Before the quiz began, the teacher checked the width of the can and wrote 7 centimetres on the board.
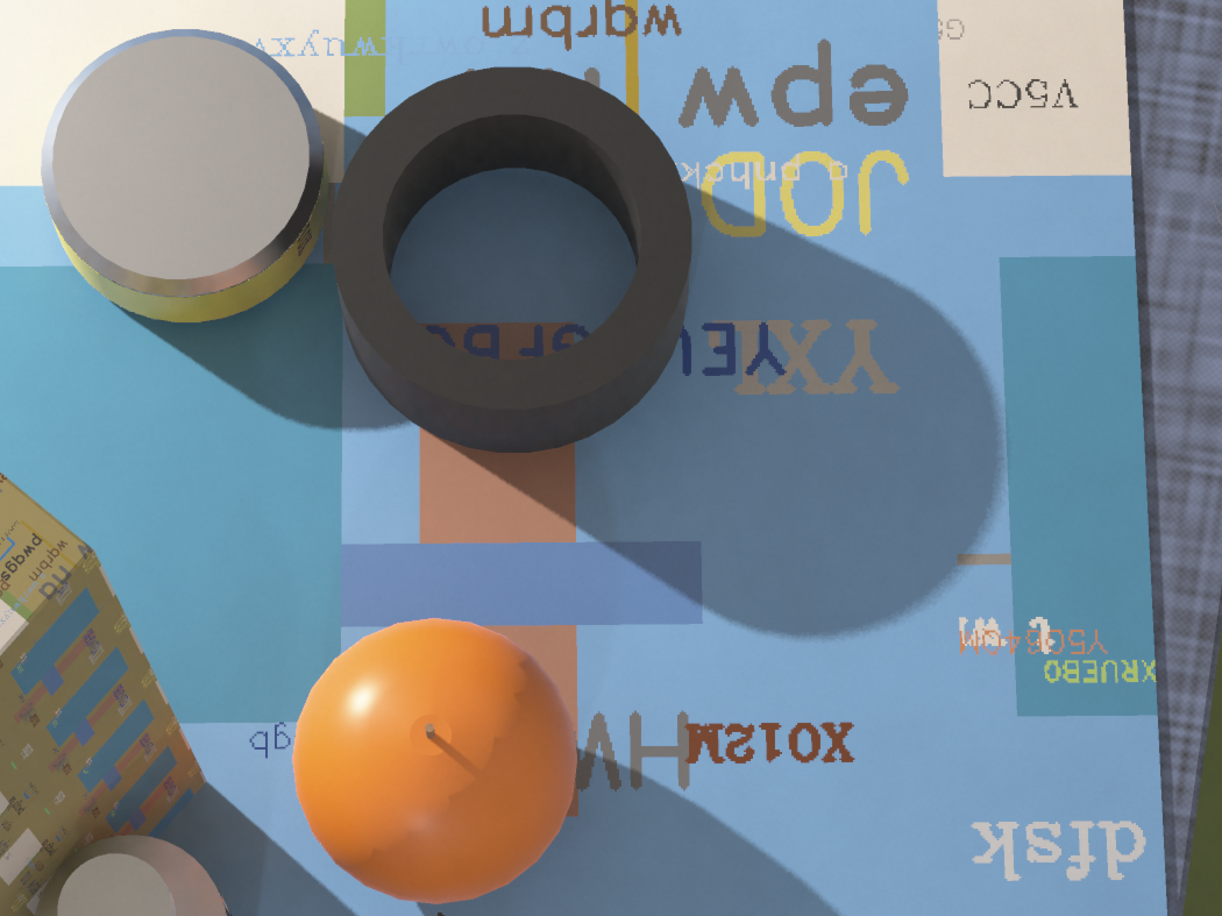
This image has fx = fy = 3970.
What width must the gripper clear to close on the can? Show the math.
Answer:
Real span = 7.0 cm, as given
No estimate is needed, so the answer is 7.0 cm.
